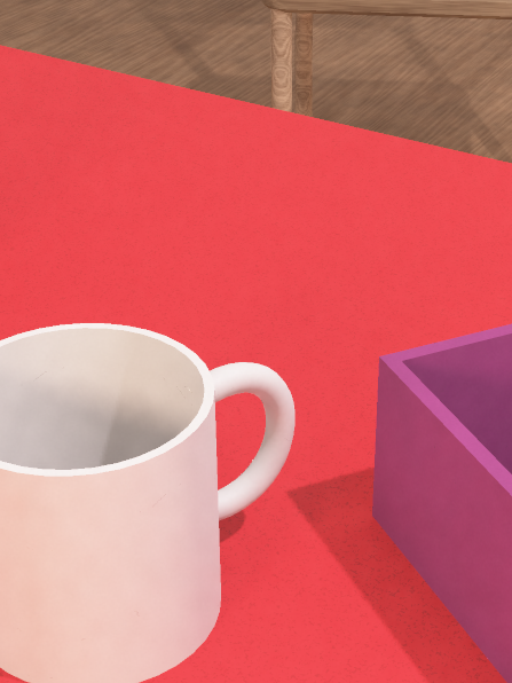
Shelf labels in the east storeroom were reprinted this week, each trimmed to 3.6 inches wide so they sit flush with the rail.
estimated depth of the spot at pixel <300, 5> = 74.8 inches
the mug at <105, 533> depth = 16.3 inches
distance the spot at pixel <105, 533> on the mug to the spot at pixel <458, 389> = 5.7 inches
